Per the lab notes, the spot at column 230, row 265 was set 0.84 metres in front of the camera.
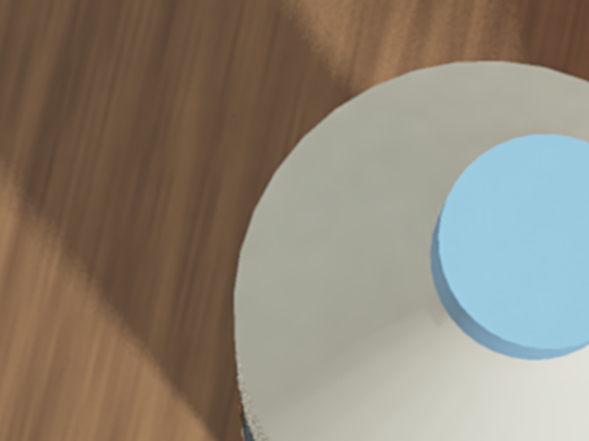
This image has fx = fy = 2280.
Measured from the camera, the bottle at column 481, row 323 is 0.419 metres away.
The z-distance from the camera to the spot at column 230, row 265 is 0.84 metres.
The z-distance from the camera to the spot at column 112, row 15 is 0.854 metres.
